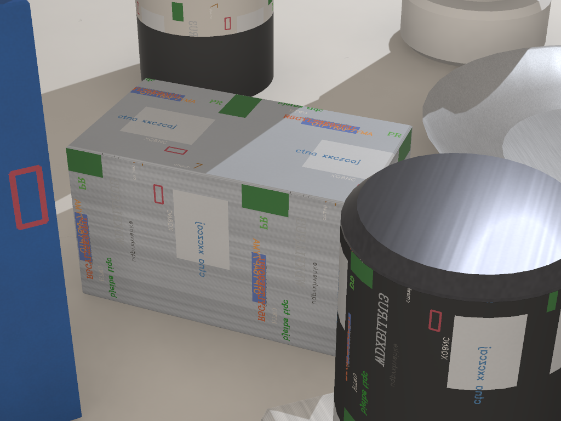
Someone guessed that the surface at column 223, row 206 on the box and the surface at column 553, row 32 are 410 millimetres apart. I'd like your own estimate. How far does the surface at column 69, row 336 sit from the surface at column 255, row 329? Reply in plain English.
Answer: My estimate is 84 millimetres.
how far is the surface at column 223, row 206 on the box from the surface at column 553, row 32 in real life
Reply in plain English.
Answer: Approximately 358 millimetres.
